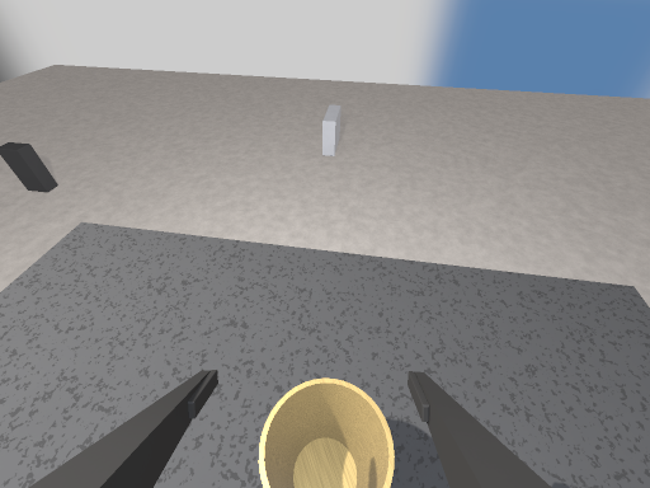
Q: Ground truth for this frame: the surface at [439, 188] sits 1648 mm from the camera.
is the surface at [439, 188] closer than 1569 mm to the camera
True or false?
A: False.
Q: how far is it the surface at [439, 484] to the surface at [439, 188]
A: 1636 mm.
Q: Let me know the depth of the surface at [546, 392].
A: 206 mm.
